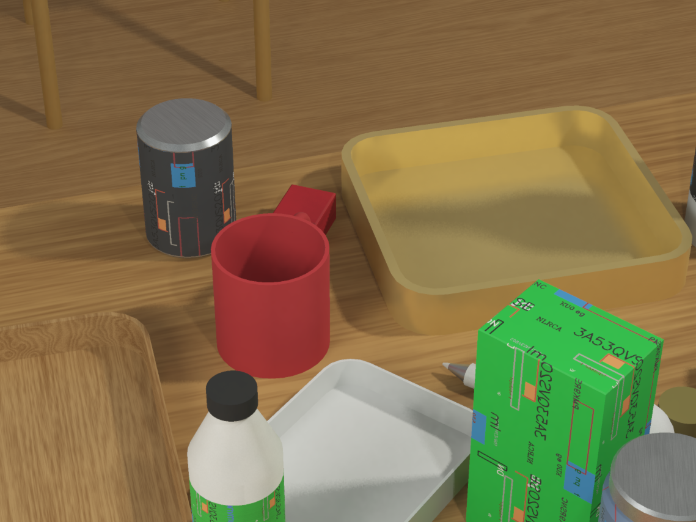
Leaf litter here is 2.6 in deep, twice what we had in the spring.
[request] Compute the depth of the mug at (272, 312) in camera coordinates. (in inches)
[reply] approx. 46.8 in
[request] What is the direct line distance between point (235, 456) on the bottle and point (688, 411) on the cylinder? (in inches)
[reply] approx. 13.9 in
